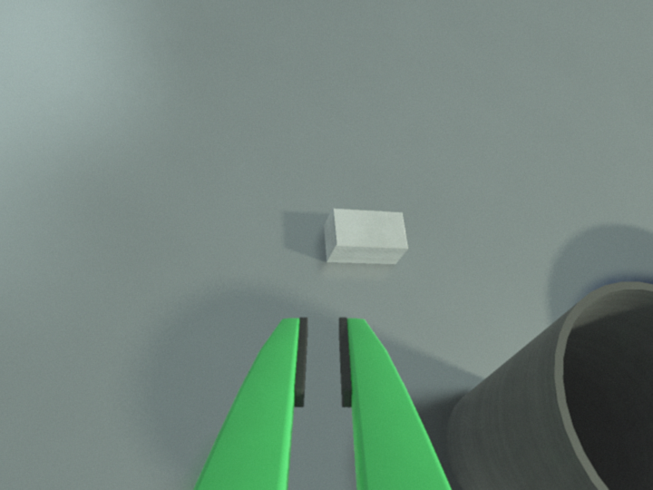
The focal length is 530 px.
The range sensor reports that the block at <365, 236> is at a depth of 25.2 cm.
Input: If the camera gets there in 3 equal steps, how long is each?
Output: 8.4 cm
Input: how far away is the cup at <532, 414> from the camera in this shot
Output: approximately 16 cm
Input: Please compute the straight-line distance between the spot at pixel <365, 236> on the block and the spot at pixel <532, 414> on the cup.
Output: approximately 11.6 cm
